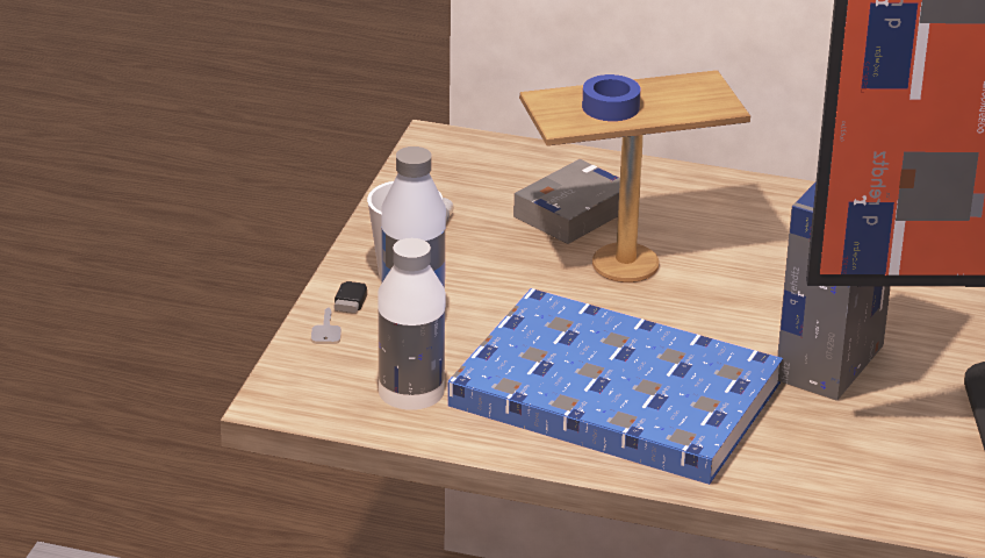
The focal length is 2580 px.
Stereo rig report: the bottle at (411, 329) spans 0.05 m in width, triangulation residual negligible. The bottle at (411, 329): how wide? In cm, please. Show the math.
Real size ~ 5.0 cm (as stated)
So the width is 5.0 cm.
